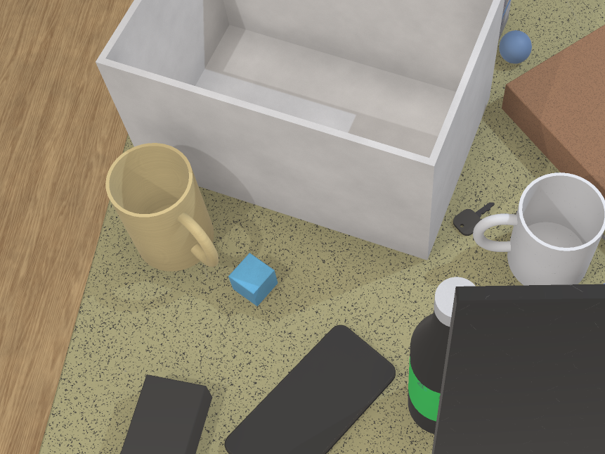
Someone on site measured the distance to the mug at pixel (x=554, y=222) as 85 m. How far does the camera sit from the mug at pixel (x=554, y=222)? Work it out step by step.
85 m can't be right, so I'll go by the picture.
True size ≈ 11.0 cm
Endpoints: (512, 271), (590, 183)
Size in pixels = sqrt((590 - 512)^2 + (271 - 183)^2) = 118 px
Focal length ≈ 930 px
Depth = focal length * true size / size in pixels = 930 * 11.0 / 118 = 86.7 cm
